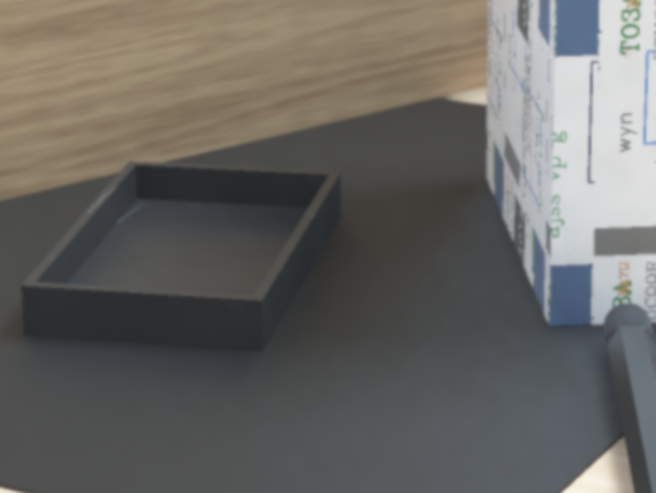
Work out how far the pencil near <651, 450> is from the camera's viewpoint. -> Roughly 0.502m.
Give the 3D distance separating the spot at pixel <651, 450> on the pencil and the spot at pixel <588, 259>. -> Roughly 0.089m.
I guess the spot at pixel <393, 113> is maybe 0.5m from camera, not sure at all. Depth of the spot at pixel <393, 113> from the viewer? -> Roughly 0.748m.
